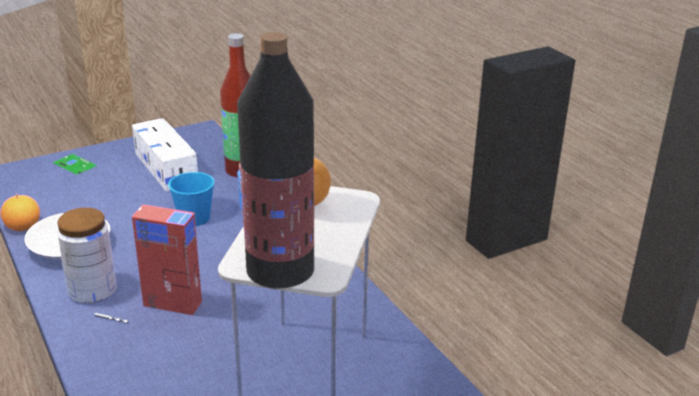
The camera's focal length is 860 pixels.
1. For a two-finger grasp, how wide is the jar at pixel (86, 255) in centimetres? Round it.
8 cm.
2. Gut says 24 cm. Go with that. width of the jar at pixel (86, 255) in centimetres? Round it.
8 cm.
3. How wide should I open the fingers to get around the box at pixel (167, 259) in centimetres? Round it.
10 cm.
